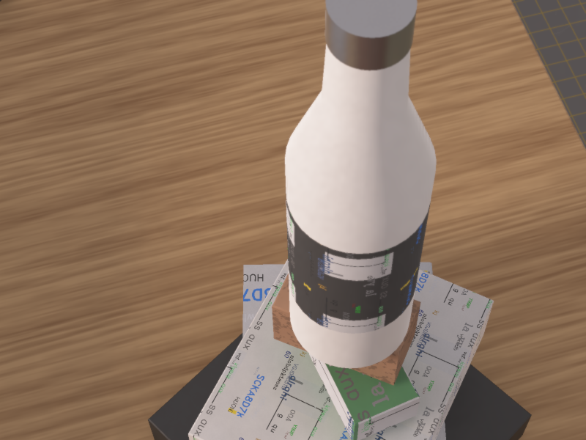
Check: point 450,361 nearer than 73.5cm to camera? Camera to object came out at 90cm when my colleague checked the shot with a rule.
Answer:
no
